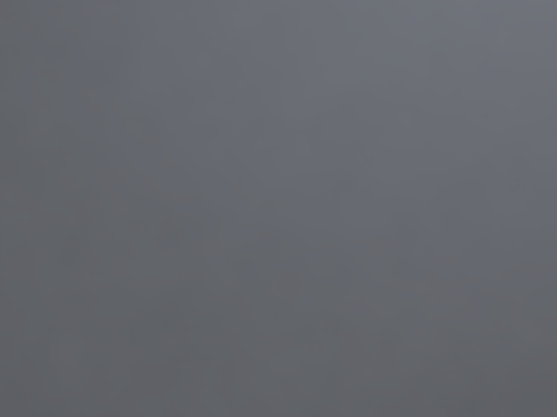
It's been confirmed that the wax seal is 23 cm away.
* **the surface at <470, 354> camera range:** 22.1 cm
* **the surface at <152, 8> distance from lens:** 18.9 cm
